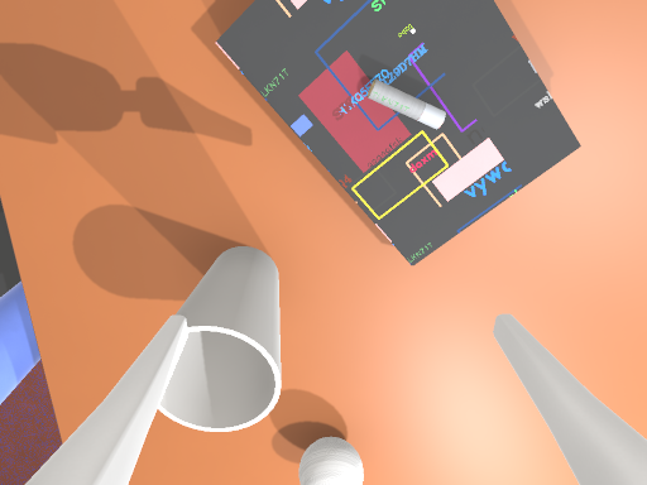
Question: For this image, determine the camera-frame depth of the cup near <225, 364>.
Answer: 269 mm

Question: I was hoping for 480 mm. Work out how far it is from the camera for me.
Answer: 269 mm

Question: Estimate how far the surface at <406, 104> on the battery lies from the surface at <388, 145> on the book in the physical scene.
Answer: 28 mm

